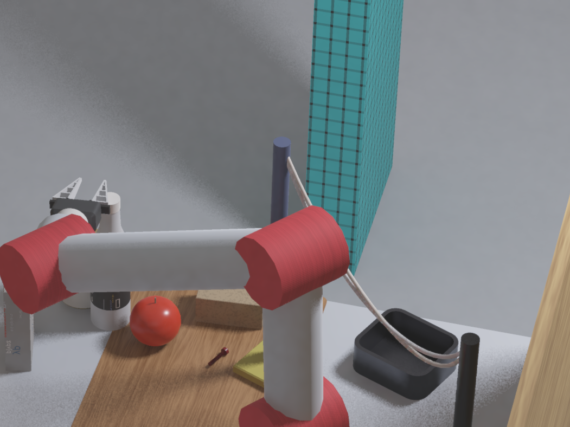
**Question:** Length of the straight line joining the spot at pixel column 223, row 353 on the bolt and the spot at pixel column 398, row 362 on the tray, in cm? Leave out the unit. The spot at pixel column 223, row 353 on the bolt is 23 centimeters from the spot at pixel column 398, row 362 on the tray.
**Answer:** 23

